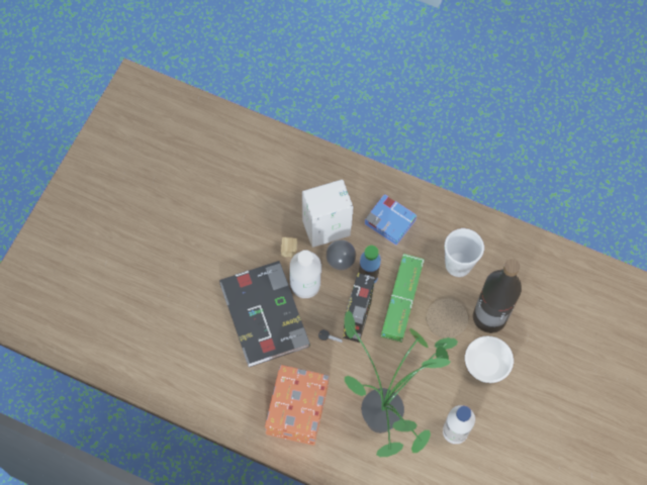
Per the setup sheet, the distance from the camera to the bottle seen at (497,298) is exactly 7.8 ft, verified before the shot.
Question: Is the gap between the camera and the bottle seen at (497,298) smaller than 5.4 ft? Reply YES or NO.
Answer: NO

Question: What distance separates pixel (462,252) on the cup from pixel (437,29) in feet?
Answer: 4.7 ft

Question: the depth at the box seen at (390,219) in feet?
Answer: 8.6 ft

